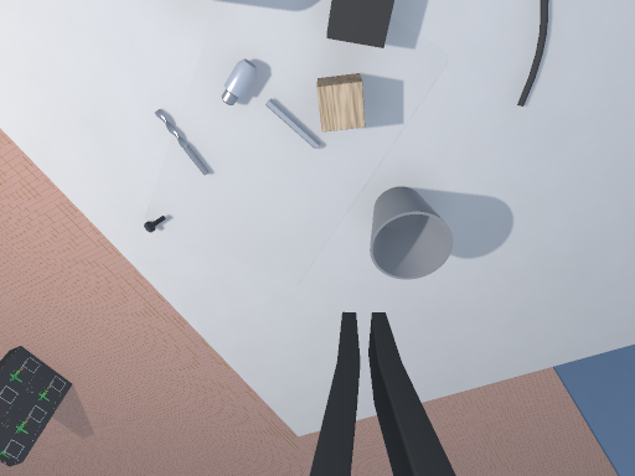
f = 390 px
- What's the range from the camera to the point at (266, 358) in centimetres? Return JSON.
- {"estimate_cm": 64}
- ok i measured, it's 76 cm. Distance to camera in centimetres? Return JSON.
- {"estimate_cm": 76}
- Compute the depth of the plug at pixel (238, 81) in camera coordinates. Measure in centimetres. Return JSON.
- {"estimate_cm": 45.3}
